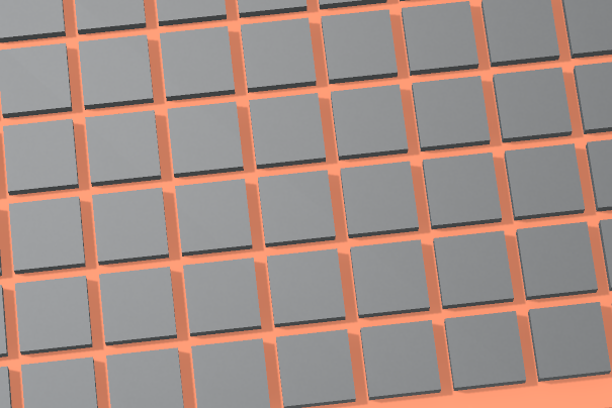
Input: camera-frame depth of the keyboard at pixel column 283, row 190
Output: Estimated at 21 inches.
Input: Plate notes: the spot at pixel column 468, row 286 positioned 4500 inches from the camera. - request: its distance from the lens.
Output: About 20 inches, going by the photo. Is 4500 inches a typo?
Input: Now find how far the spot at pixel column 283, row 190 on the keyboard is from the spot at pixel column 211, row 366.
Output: roughly 2 inches
